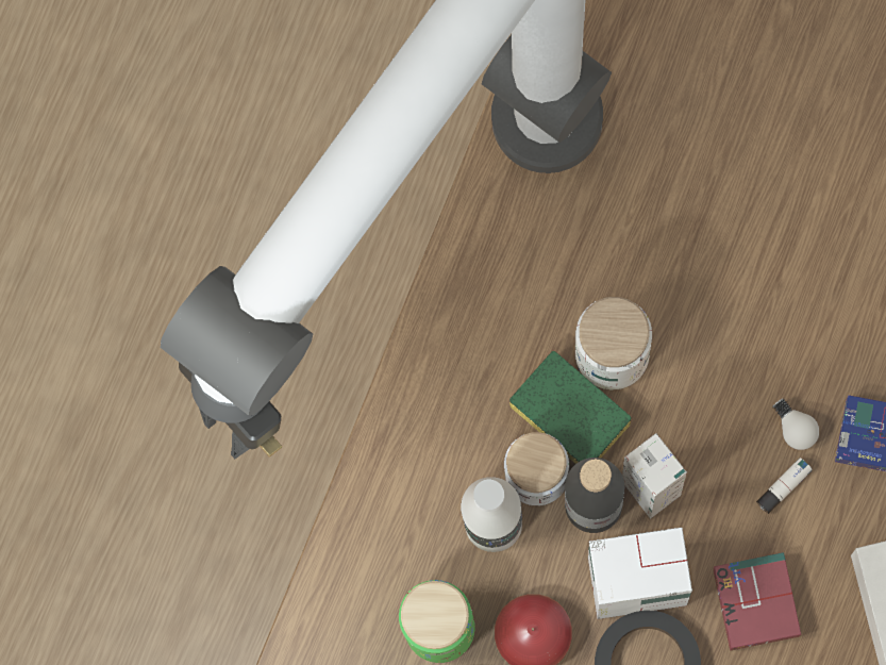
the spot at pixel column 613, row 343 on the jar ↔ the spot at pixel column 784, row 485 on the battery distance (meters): 0.25
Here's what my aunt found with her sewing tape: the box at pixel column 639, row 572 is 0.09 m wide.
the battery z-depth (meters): 3.34
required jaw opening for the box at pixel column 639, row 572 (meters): 0.09
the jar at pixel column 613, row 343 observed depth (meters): 3.25
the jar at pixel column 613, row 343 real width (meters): 0.07
